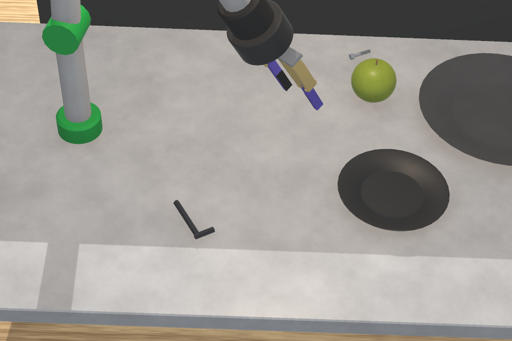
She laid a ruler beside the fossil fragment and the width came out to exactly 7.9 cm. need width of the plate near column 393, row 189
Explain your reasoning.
Depth: about 139.4 cm
Edges: (338, 180), (448, 199)
Size in pixels = sqrt((448 - 338)^2 + (199 - 180)^2) = 112 px
Focal length: about 960 px
True size = depth * size in pixels / focal length = 139.4 * 112 / 960 = 16.3 cm
